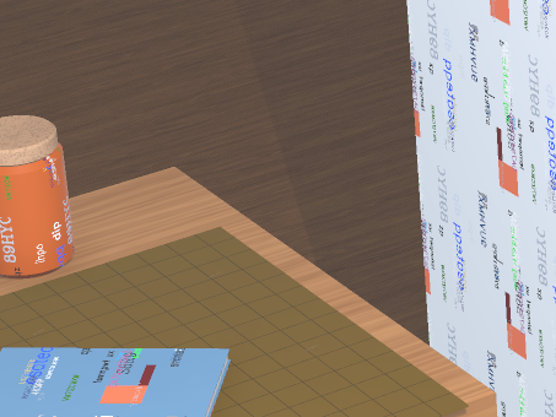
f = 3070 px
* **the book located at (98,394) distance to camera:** 2.31 metres
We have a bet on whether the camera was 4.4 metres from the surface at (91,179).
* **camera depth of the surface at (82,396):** 2.31 metres
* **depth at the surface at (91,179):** 4.34 metres
